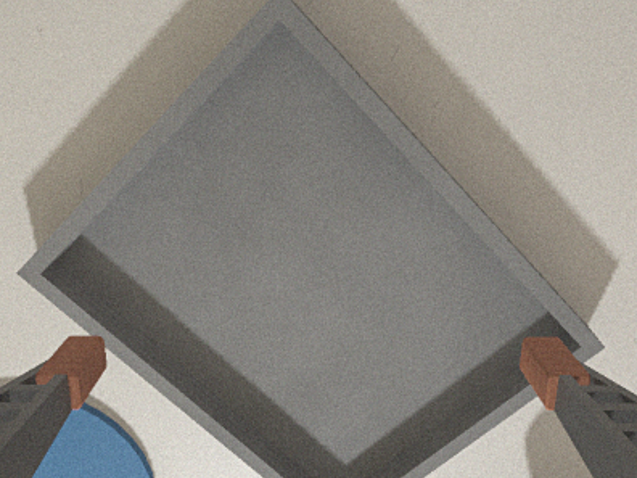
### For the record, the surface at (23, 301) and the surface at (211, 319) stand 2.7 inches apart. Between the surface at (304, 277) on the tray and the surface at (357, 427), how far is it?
2.5 inches

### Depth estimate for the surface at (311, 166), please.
8 inches

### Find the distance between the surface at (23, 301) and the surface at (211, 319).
2.7 inches

